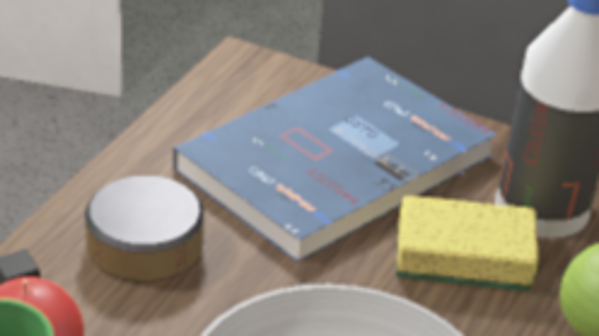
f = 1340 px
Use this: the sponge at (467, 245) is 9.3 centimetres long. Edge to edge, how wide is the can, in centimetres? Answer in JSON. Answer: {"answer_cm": 8.3}
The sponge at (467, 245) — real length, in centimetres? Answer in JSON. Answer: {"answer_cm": 9.3}
